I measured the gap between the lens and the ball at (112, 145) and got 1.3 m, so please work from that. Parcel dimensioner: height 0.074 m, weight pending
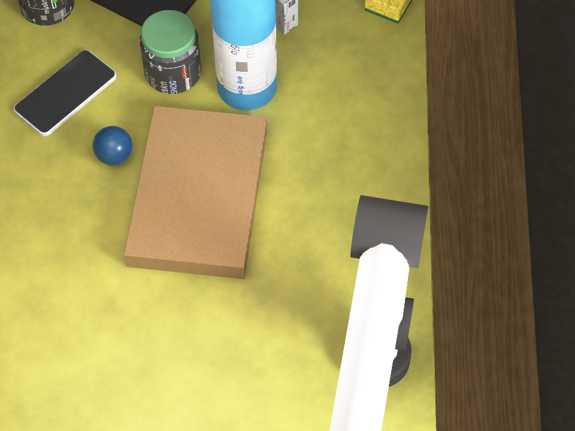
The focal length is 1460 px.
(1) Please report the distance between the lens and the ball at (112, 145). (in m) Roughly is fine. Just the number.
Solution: 1.3
